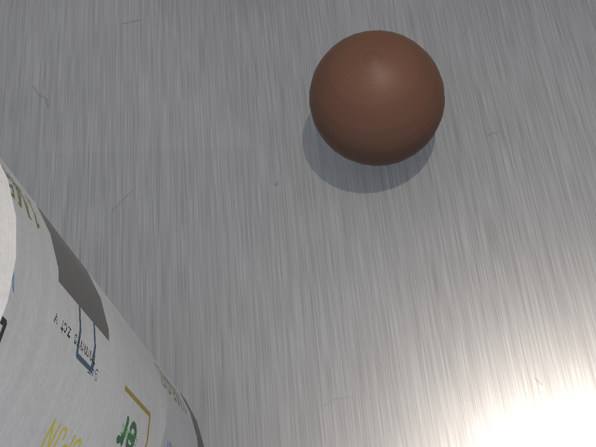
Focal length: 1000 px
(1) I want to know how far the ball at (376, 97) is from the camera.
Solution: The ball at (376, 97) sits about 23.8 centimeters away.
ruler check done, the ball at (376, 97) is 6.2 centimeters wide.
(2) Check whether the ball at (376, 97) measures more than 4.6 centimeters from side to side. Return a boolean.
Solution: True
